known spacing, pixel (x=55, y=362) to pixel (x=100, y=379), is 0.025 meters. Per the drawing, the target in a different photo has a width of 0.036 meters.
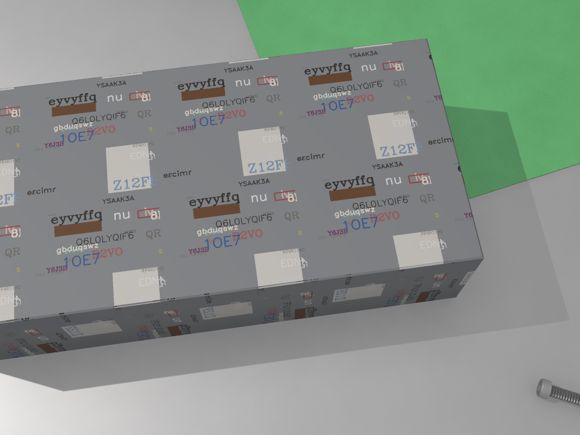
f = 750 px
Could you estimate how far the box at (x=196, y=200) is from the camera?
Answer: The depth of the box at (x=196, y=200) is 0.344 meters.
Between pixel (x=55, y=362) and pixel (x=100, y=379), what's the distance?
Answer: A straight line from pixel (x=55, y=362) to pixel (x=100, y=379) would be 0.025 meters long.
